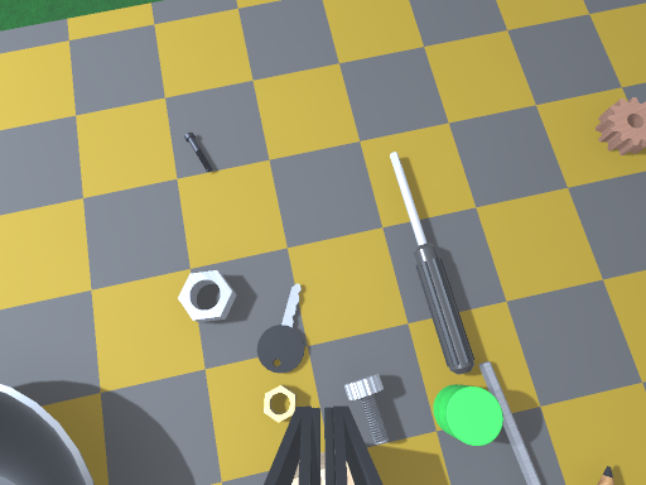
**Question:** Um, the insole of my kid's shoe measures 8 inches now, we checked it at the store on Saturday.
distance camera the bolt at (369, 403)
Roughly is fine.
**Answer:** Around 9 inches.

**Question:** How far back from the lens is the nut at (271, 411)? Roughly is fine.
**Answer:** Around 10 inches.

